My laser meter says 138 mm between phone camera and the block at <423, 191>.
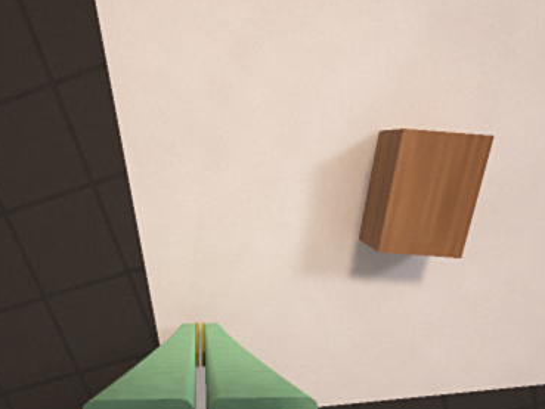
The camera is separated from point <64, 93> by 129 mm.
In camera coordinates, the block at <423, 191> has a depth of 138 mm.
